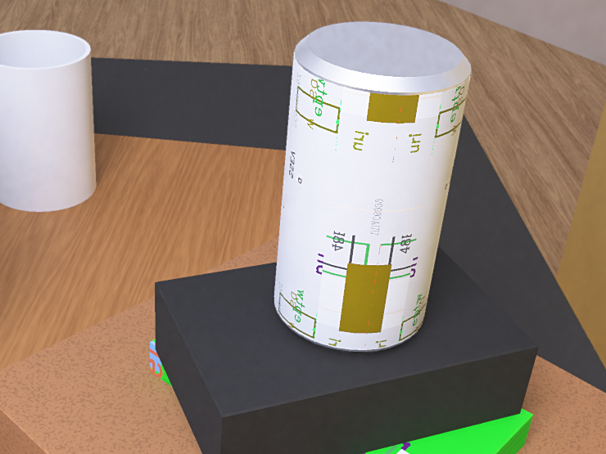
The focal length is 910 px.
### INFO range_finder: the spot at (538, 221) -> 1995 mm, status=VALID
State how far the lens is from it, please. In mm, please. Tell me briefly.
1995 mm, as you mentioned.

